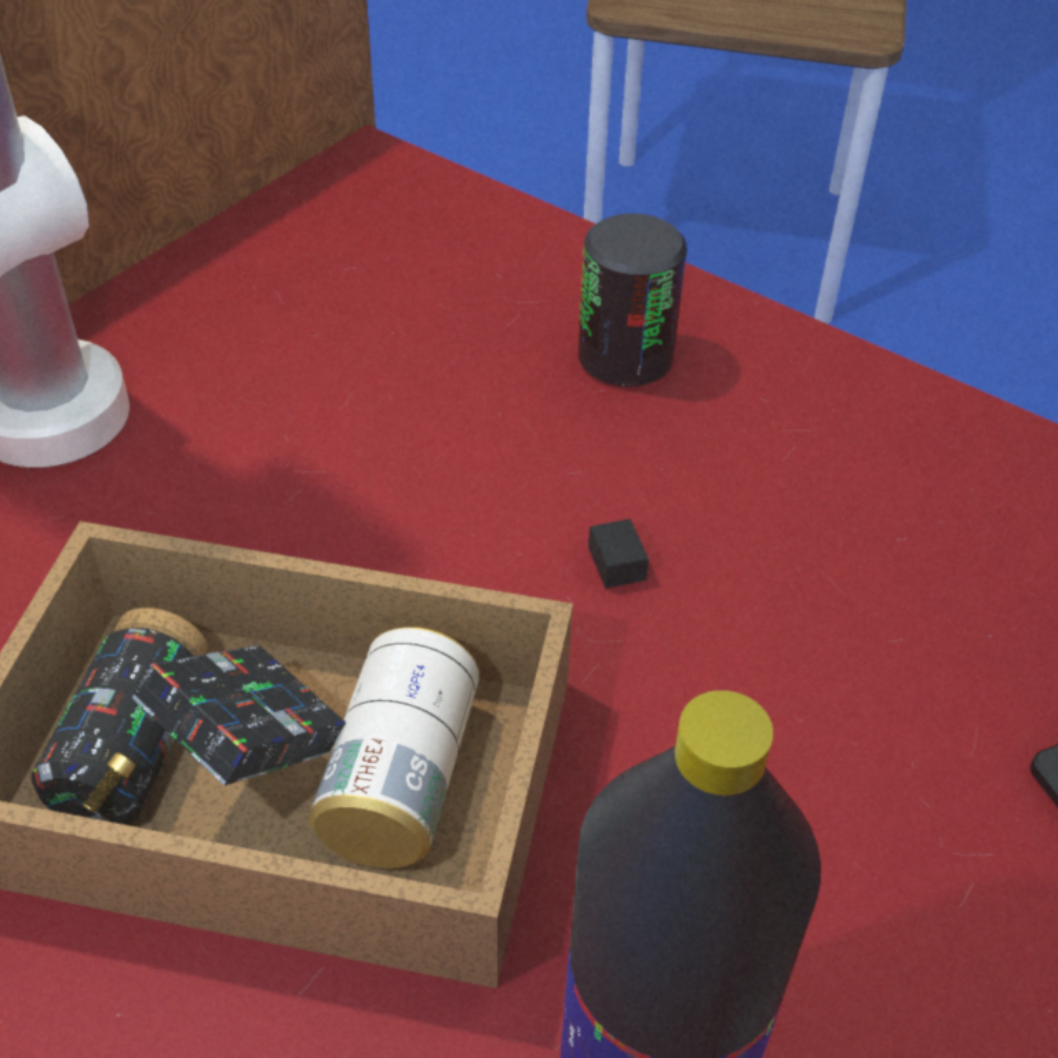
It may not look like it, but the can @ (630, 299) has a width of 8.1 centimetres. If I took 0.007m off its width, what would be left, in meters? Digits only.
0.074

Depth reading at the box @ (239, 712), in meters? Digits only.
0.781

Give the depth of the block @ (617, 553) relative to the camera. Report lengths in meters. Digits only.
0.996

